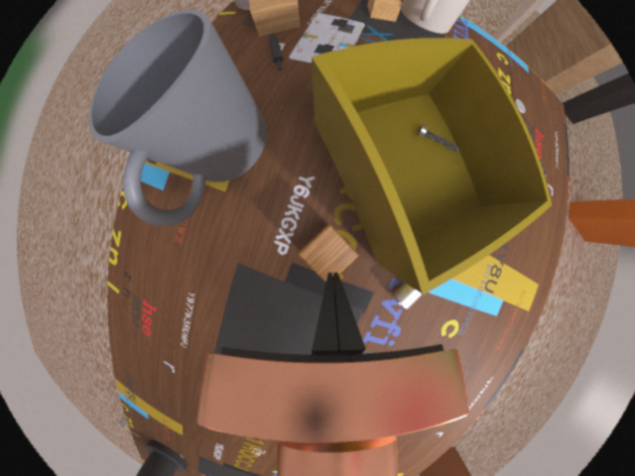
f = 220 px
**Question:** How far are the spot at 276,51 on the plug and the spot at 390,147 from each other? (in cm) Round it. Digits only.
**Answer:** 14

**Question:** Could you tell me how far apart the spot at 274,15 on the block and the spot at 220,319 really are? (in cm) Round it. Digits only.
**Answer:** 30

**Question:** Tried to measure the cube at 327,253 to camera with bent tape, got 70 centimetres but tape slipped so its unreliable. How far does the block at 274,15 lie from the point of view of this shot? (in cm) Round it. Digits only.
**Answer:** 13

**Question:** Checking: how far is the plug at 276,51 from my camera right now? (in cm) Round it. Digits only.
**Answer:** 15

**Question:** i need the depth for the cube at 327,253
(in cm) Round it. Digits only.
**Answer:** 14

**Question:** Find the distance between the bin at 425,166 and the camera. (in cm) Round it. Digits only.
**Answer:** 16

